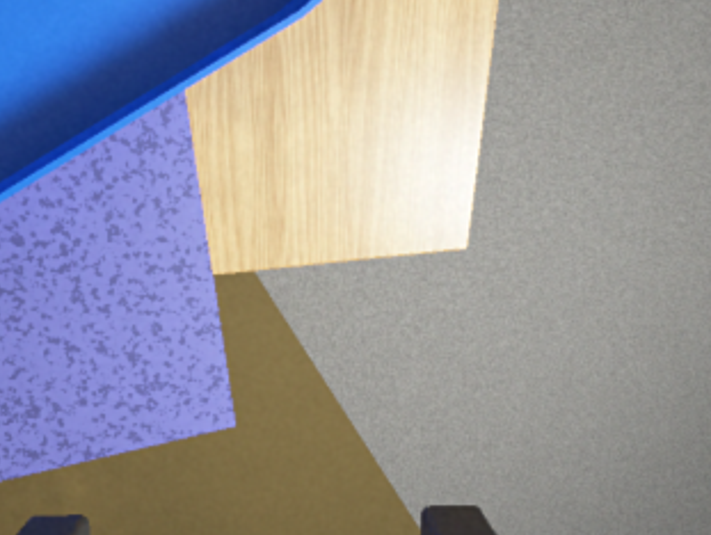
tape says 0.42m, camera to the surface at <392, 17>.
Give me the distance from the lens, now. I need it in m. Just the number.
0.42
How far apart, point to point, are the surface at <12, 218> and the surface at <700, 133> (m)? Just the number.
1.98
